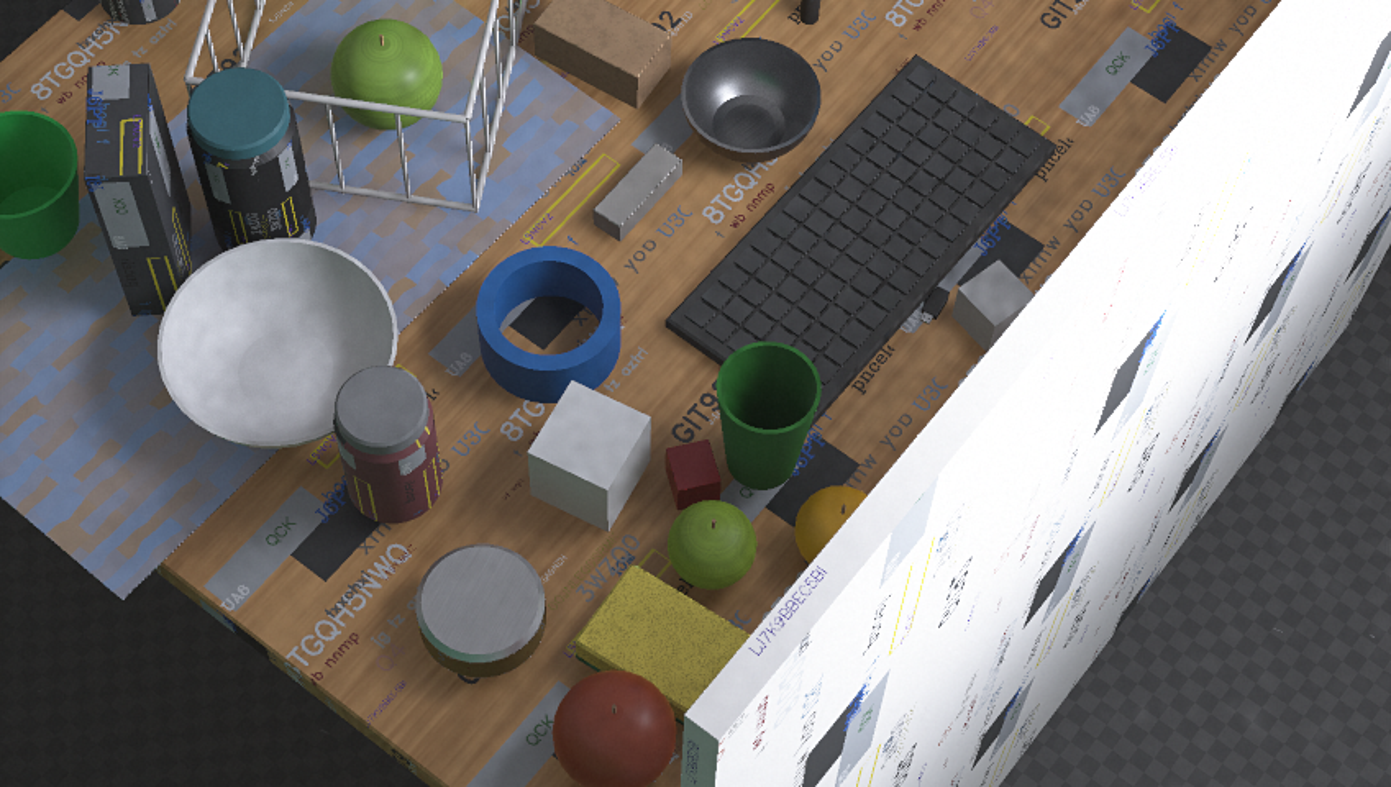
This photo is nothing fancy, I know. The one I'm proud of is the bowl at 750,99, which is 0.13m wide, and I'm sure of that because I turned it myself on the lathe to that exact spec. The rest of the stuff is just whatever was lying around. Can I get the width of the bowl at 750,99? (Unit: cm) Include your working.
Physical size = 13.0 cm (as stated)
No estimate is needed, so the answer is 13.0 cm.
